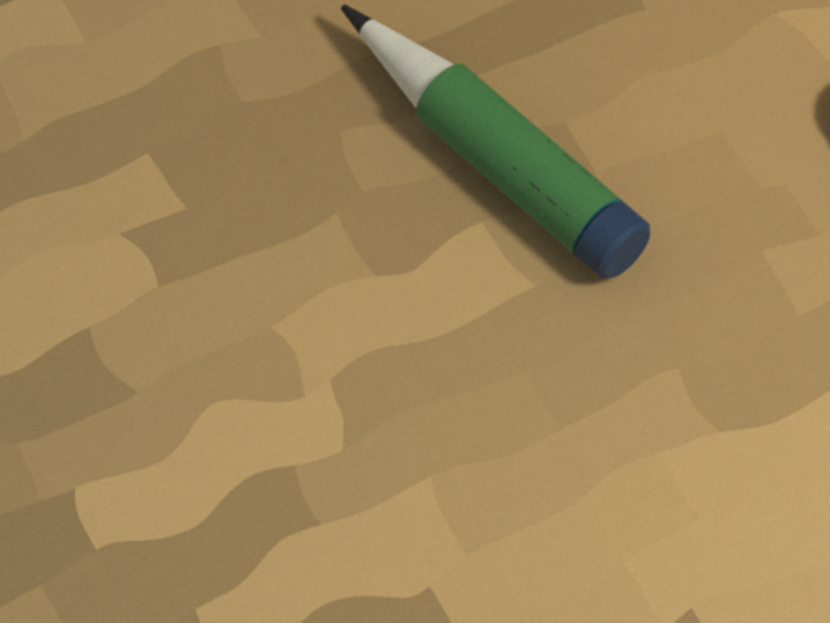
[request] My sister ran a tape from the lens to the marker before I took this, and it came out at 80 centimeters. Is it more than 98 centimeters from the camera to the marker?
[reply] no
